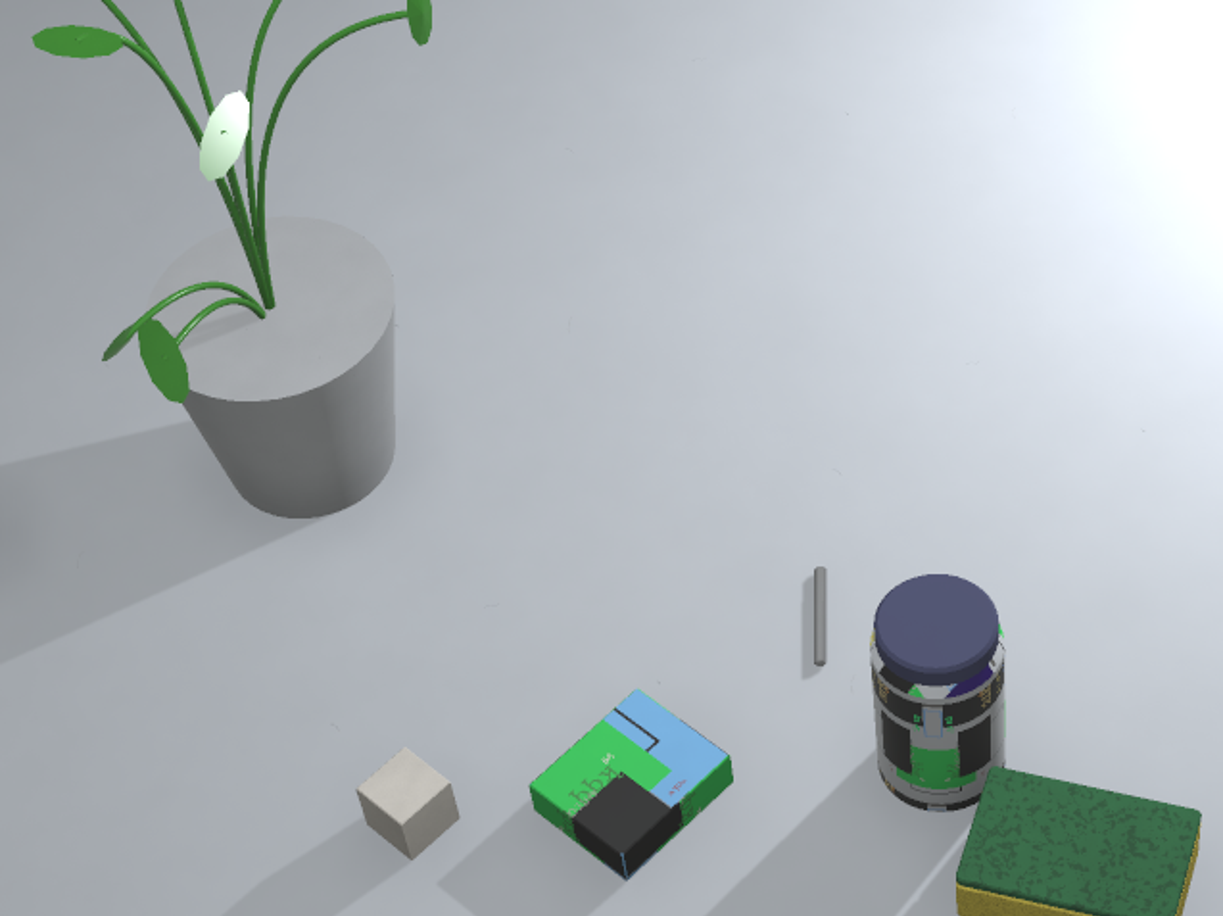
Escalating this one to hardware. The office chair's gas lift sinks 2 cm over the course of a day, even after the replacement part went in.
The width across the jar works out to 7 cm.
